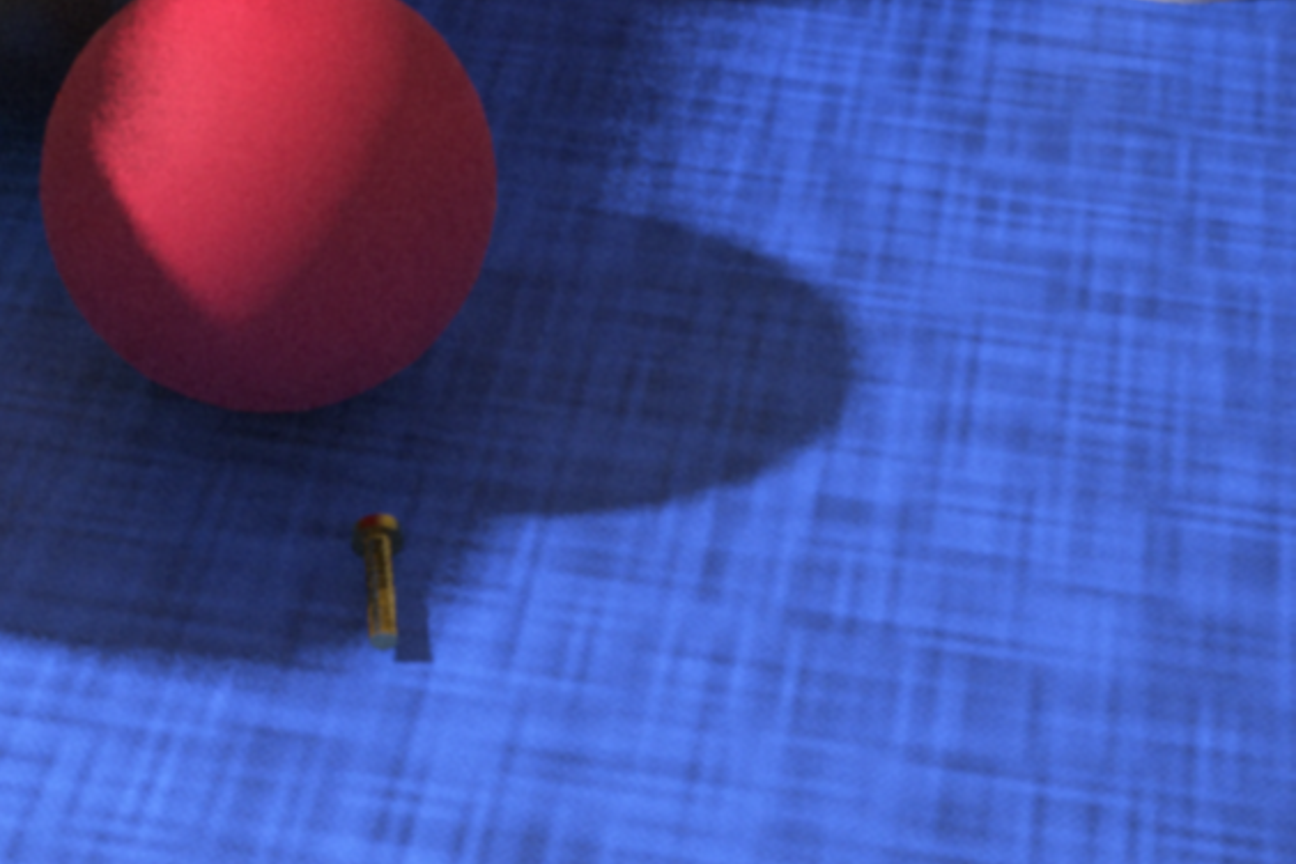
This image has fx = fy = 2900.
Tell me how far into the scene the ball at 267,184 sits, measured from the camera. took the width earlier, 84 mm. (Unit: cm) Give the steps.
Real size ≈ 8.4 cm (your figure)
Endpoints: (107, 23), (429, 345)
Apparent size = sqrt((429 - 107)^2 + (345 - 23)^2) = 455 px
Depth = focal length * real size / apparent size = 2900 * 8.4 / 455 = 53.5 cm
